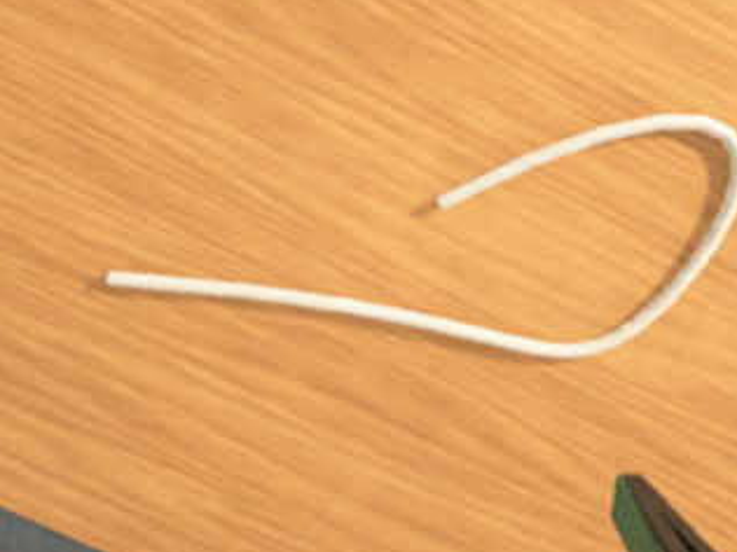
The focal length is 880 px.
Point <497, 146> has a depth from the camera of 10 inches.
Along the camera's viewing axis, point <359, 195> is 10 inches out.
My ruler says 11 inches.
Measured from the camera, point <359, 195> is 11 inches away.
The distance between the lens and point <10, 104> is 10 inches.
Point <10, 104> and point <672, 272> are 9 inches apart.
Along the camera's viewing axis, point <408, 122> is 11 inches out.
